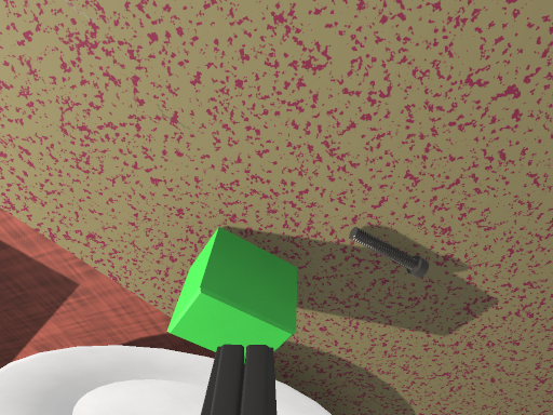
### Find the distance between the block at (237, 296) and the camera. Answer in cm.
Approx. 13.9cm

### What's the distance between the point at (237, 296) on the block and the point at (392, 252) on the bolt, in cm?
Approx. 7.1cm

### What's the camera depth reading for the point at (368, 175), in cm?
Approx. 14.7cm

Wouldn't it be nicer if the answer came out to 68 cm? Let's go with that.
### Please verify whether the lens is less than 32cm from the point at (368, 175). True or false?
True

